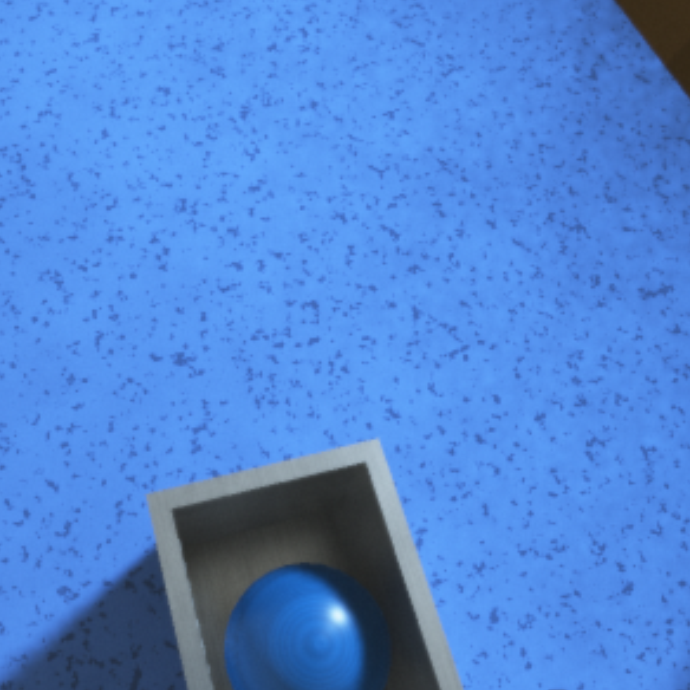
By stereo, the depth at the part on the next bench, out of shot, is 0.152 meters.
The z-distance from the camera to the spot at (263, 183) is 0.263 meters.
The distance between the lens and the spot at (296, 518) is 0.205 meters.
